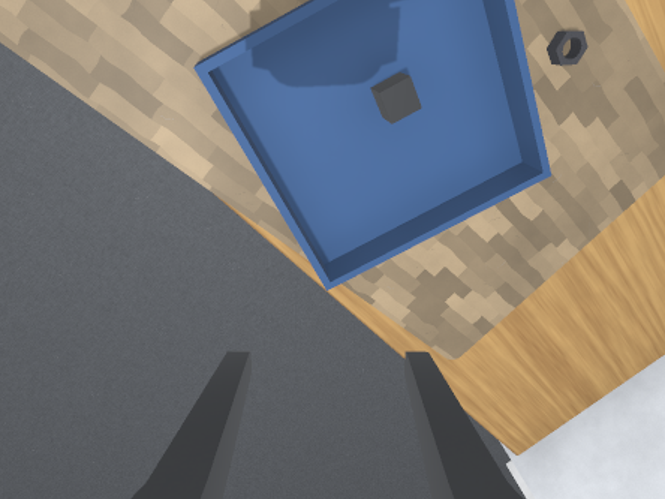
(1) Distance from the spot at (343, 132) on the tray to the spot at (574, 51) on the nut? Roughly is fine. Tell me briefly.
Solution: ~8in
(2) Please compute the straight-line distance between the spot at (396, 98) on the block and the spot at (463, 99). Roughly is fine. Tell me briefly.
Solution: Approximately 3in.
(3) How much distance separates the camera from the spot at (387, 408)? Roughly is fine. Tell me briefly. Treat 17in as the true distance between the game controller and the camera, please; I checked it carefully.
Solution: Roughly 76in.
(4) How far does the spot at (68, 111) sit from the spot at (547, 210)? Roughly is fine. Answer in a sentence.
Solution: The distance is about 47in.
